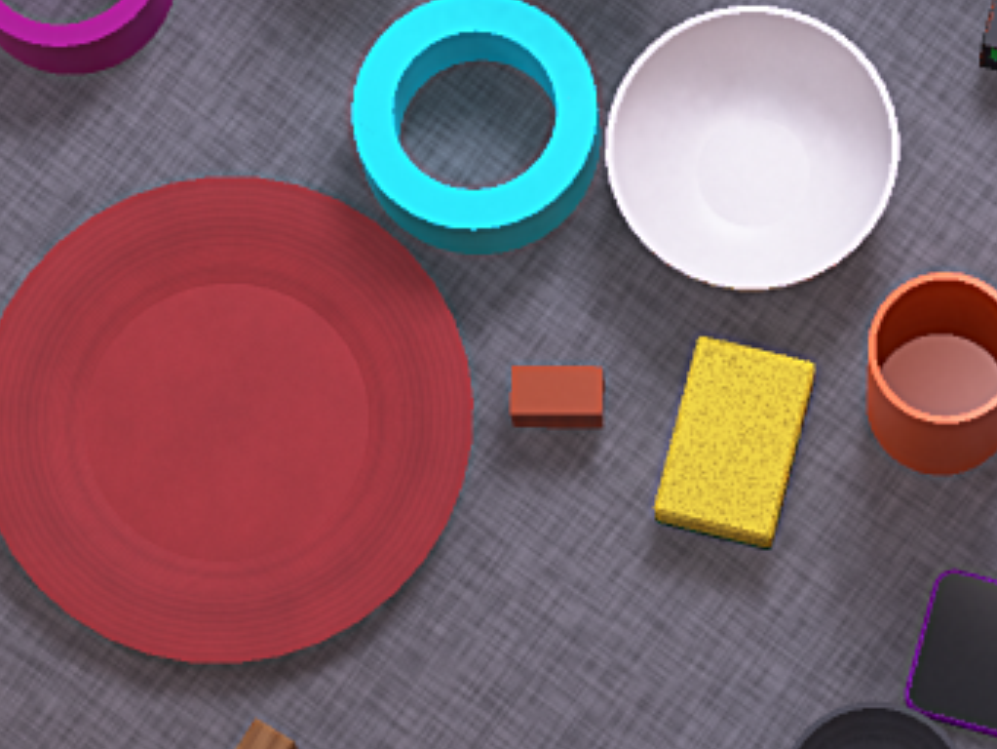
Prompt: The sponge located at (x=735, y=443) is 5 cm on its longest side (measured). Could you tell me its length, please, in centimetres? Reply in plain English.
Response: The overall length of the sponge located at (x=735, y=443) works out to 5 cm.

